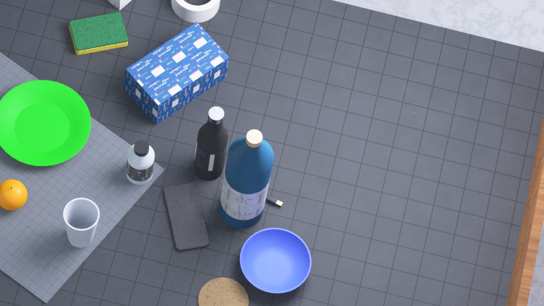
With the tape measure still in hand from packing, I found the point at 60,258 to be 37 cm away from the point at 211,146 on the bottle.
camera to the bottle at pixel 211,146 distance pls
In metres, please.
4.49 m from the camera.
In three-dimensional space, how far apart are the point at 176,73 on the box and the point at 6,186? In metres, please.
0.42 m
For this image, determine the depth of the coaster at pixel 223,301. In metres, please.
Depth: 4.49 m.
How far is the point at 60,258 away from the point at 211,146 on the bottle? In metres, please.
I'll go with the given 0.37 m.
